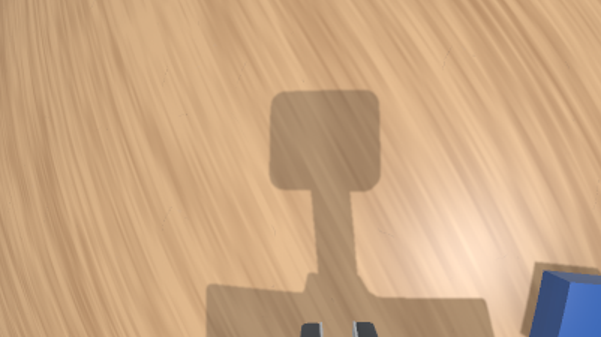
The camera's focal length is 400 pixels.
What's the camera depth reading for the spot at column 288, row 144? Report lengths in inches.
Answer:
7.1
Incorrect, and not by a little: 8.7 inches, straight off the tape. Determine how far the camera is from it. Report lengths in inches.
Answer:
8.7
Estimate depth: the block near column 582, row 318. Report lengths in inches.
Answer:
5.4
